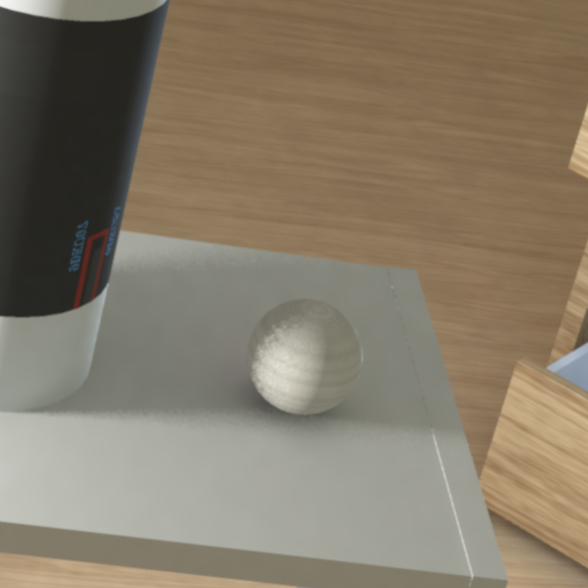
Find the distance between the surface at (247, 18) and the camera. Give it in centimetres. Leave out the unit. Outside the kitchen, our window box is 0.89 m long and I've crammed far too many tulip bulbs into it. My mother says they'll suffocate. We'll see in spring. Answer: 284.5
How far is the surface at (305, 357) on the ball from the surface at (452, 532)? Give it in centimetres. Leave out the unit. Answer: 8.3
